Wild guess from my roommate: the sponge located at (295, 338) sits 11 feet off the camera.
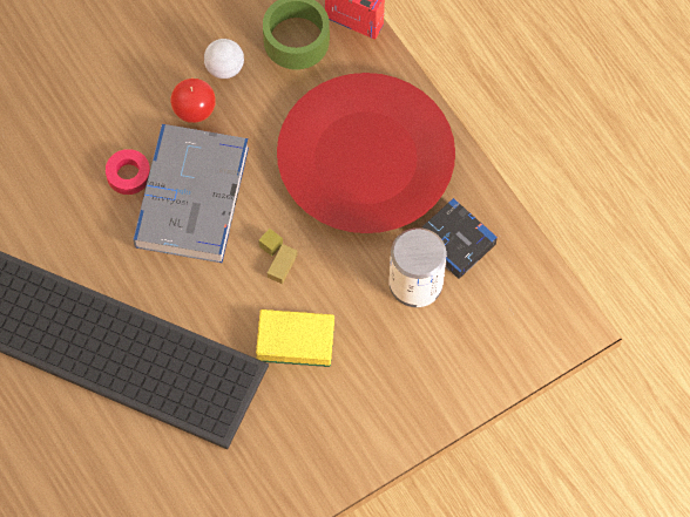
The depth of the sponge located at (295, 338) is 9.7 feet.
